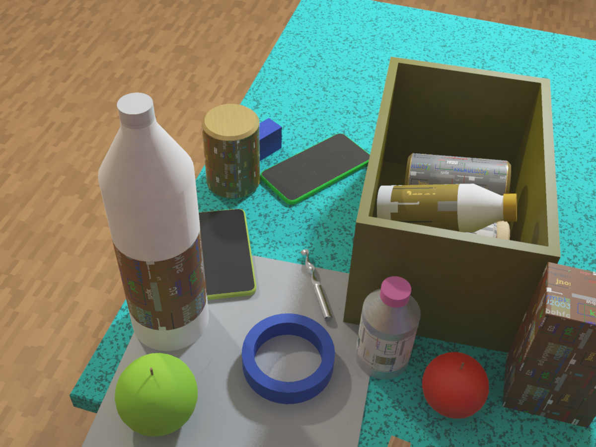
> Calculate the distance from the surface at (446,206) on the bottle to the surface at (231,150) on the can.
About 292 mm.
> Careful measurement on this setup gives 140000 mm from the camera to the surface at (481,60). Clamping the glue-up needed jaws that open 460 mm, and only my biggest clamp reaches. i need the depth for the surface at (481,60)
It looks closer to 1225 mm, so I'd double-check that 140000 mm.
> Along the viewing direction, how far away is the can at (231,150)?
About 911 mm.
